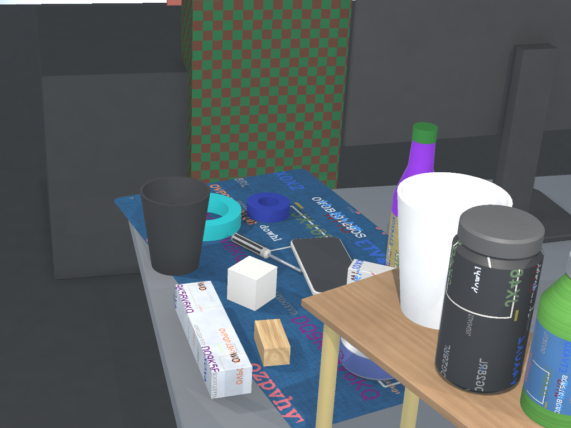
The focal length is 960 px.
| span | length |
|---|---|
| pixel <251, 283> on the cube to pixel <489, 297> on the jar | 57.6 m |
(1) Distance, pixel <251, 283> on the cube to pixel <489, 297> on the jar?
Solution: It looks closer to 57.6 cm, so I'd double-check that 57.6 m.
